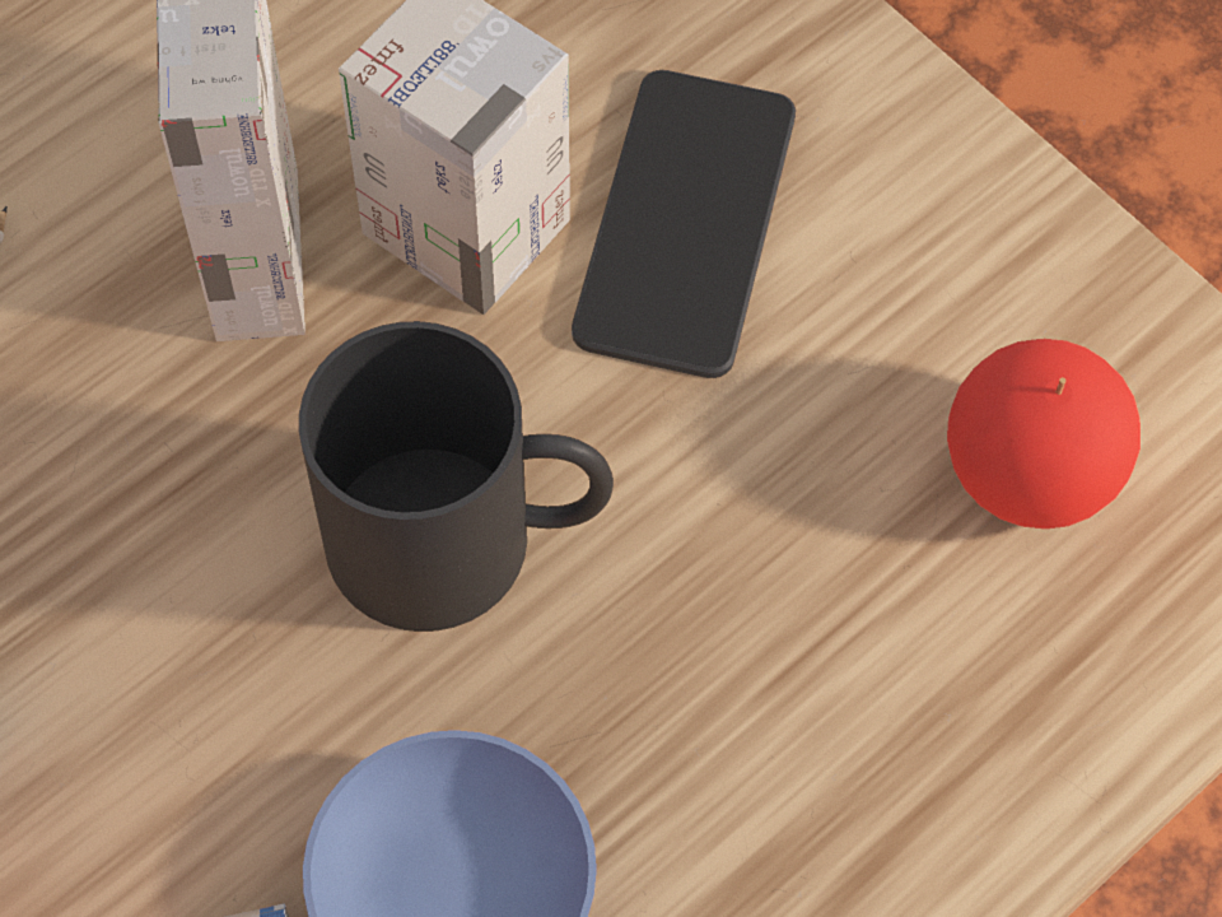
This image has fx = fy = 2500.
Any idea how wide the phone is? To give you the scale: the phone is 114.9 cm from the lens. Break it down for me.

Distance ≈ 114.9 cm, as given
Opposite edges: (606, 203), (763, 242)
Span in pixels = √((763 − 606)² + (242 − 203)²) = 162 px
Real span = distance × span in pixels ÷ focal length = 114.9 × 162 ÷ 2500 = 7.4 cm
